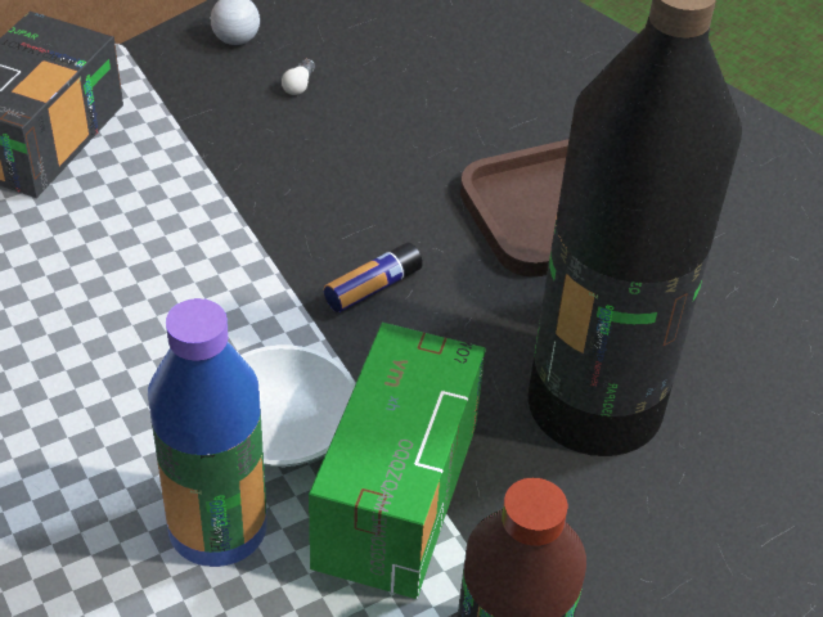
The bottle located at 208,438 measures 0.06 m across.
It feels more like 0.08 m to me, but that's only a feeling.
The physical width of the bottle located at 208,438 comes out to 0.06 m.
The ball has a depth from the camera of 1.11 m.
